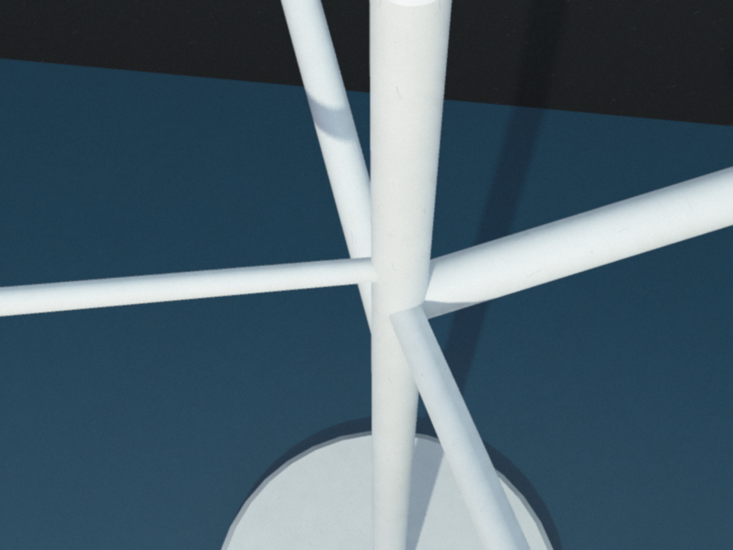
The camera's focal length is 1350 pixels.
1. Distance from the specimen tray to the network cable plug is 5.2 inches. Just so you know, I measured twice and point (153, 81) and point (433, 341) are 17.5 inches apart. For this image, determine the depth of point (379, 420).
About 13.8 inches
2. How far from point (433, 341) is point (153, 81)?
17.5 inches
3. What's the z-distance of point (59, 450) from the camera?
About 23.8 inches
